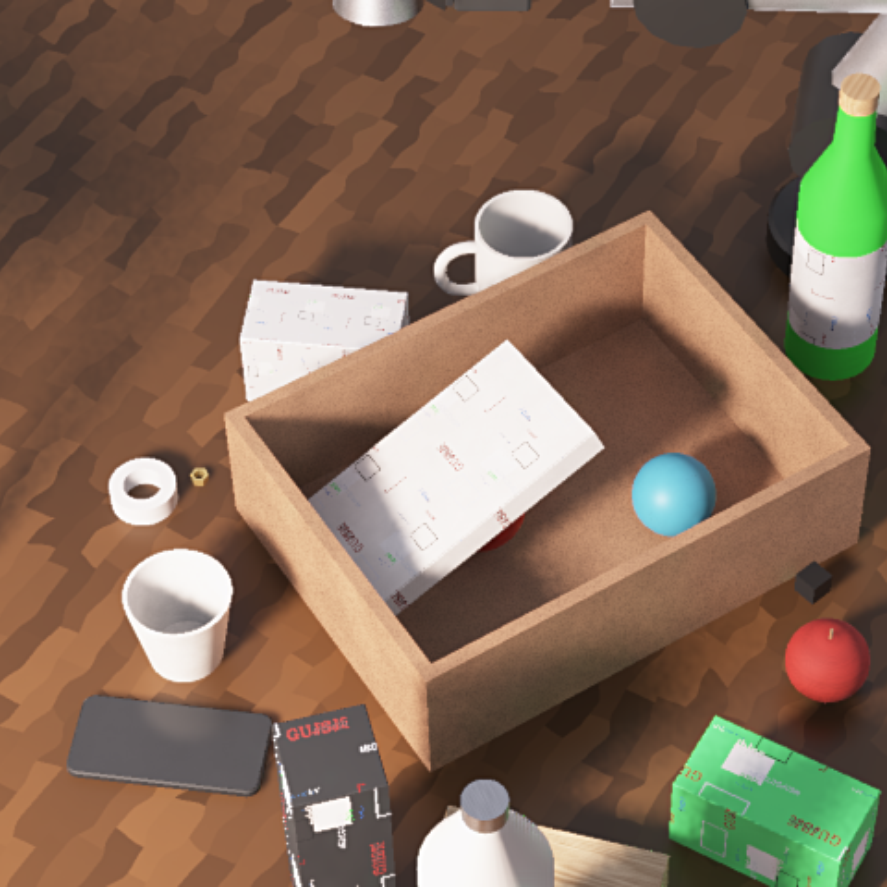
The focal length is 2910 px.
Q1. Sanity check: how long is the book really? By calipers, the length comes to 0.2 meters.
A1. 0.2 meters

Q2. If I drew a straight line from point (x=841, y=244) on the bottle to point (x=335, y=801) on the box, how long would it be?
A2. about 0.65 meters

